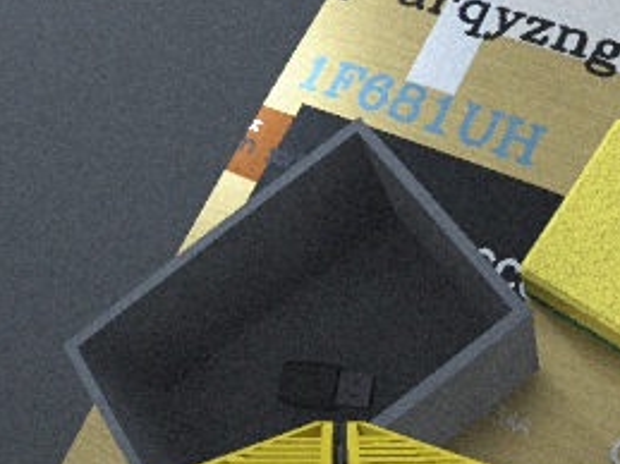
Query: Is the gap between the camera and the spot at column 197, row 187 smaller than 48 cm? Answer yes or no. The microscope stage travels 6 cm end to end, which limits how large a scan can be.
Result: Yes.
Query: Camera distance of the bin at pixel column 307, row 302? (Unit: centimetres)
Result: ~31 cm.
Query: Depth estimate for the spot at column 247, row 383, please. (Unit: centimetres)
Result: ~31 cm.
